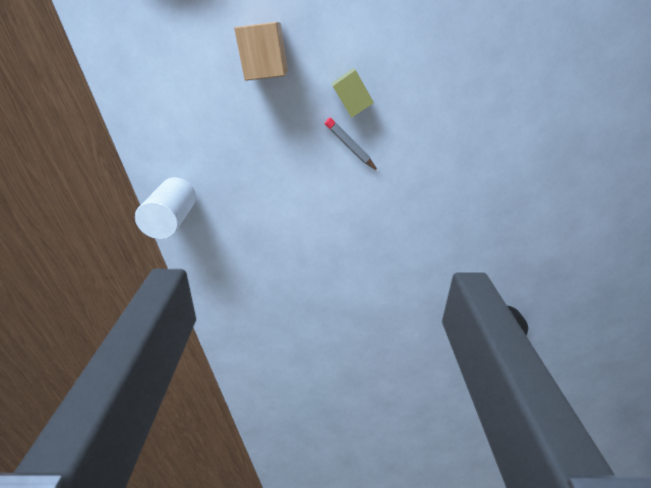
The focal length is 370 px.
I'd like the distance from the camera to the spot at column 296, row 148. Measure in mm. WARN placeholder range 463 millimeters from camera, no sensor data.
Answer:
438 millimeters
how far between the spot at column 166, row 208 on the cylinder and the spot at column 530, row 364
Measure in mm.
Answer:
377 millimeters
